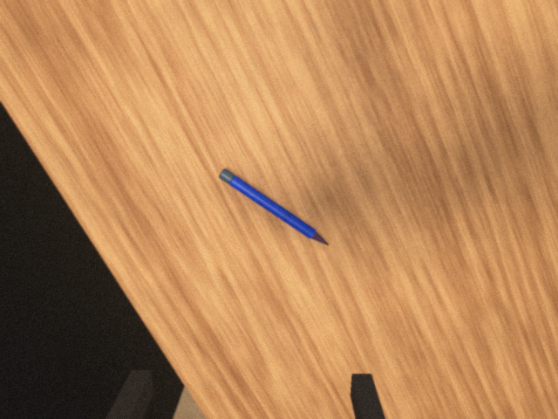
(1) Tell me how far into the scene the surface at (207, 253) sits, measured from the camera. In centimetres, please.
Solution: 35.1 cm.
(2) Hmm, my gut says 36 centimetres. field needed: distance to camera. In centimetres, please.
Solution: 35.1 cm.
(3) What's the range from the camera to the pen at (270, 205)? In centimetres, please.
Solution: 33 cm.
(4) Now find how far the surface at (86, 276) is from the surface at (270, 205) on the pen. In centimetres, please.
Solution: 71 cm.
